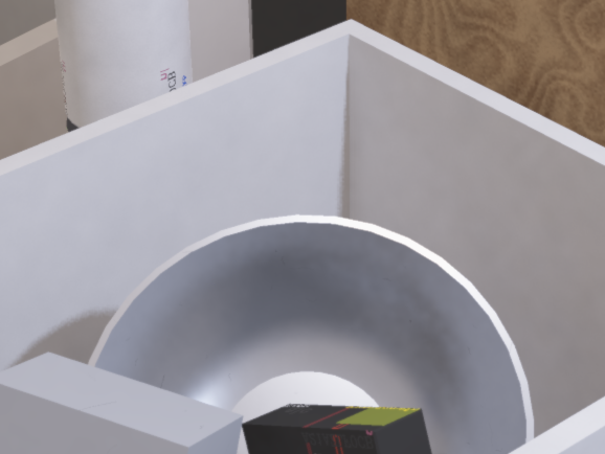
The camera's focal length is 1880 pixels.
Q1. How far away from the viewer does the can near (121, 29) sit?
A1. 1016 mm

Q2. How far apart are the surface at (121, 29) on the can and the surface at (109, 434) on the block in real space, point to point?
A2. 355 mm

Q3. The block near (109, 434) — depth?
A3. 715 mm

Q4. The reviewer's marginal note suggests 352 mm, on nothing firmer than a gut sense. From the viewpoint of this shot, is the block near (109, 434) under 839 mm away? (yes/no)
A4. yes

